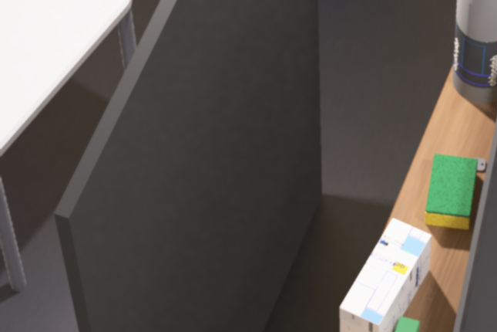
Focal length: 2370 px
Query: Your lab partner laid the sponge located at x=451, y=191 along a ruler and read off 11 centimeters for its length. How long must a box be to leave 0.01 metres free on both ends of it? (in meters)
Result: 0.13 metres
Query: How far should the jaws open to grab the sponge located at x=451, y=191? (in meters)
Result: 0.07 metres
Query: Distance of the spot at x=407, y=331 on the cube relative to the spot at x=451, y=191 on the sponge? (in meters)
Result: 0.24 metres
